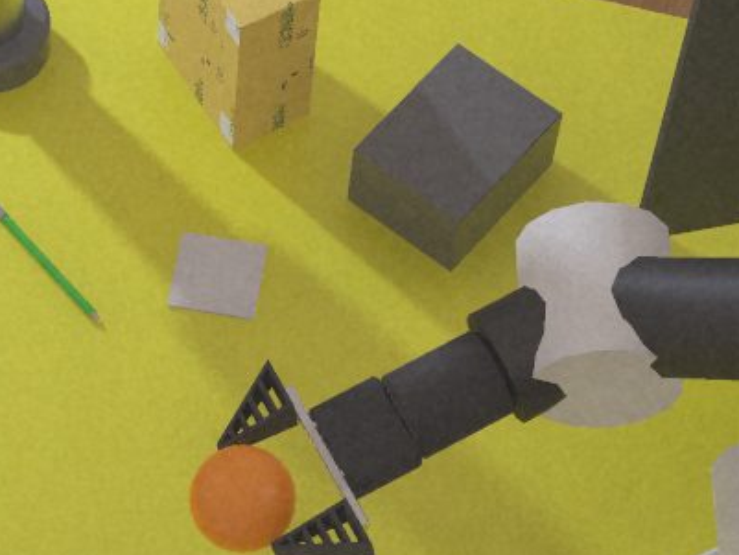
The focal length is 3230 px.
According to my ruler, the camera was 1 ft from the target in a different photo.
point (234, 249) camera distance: 7.3 ft.
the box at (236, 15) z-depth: 7.1 ft.
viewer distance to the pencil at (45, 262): 7.2 ft.
